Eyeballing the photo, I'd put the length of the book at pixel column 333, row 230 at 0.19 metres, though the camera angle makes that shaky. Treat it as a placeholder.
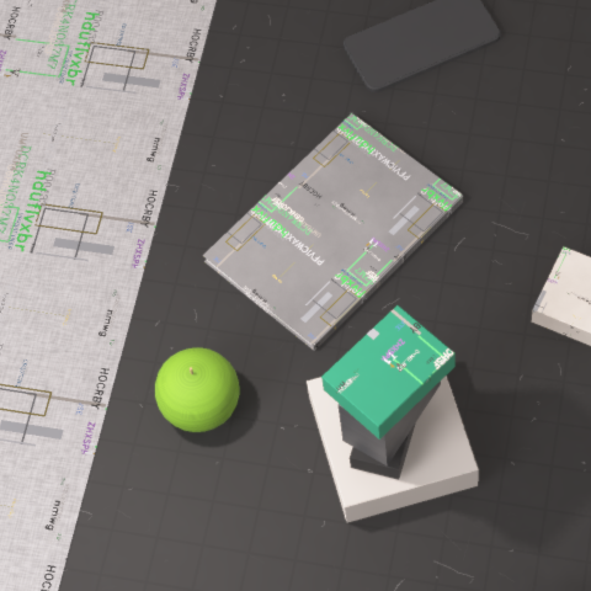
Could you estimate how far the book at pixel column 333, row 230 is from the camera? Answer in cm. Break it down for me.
Physical size ≈ 21.2 cm
Endpoints: (257, 304), (406, 155)
Size in the image = √((406 − 257)² + (304 − 155)²) = 211 px
Focal length ≈ 1770 px
Depth = focal length × physical size ÷ size in the image = 1770 × 21.2 ÷ 211 = 177.8 cm
